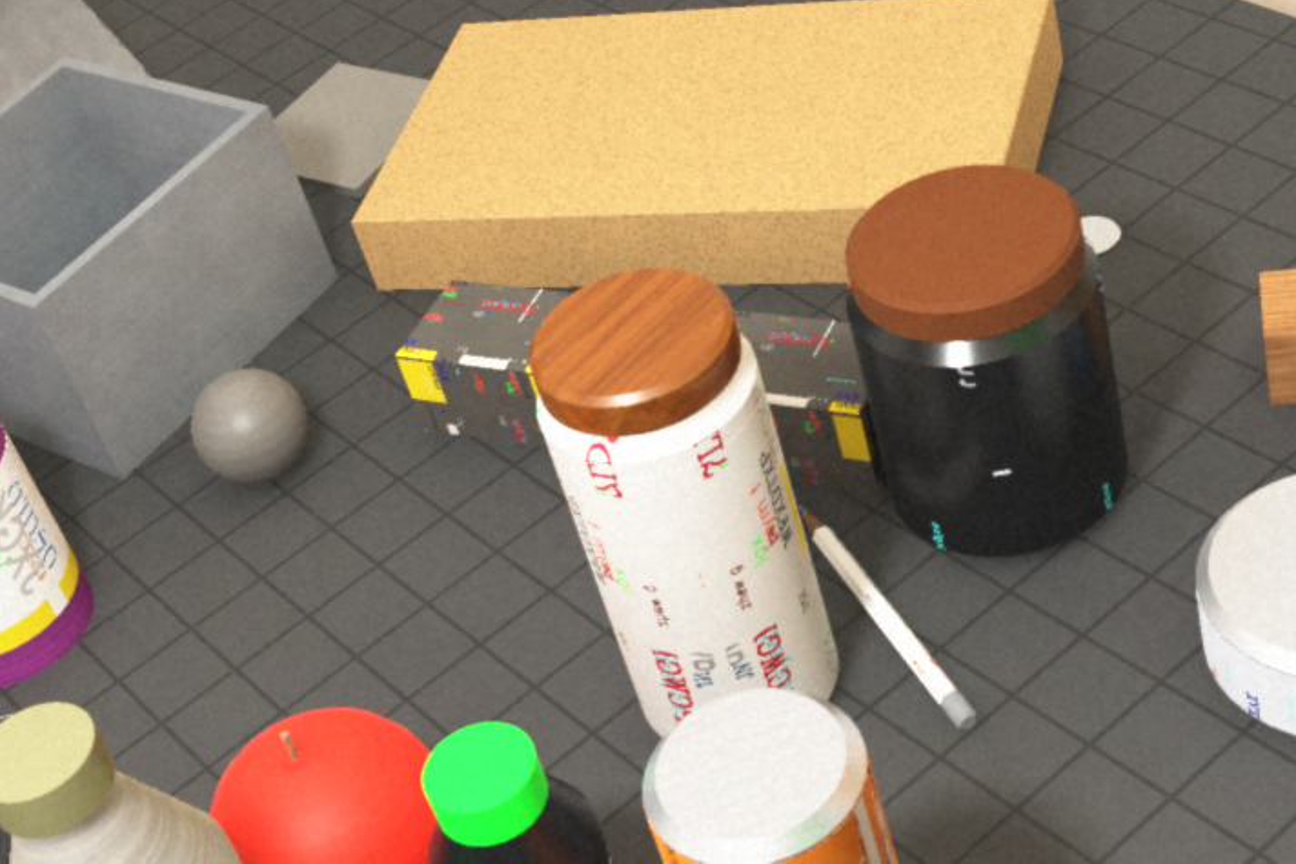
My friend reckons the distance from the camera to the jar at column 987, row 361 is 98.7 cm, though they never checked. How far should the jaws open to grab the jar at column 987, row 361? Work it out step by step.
Depth ≈ 73.6 cm
Edges: (864, 389), (1107, 333)
Apparent size = sqrt((1107 - 864)^2 + (389 - 333)^2) = 249 px
Focal length ≈ 2410 px
Actual size = depth * apparent size / focal length = 73.6 * 249 / 2410 = 7.6 cm
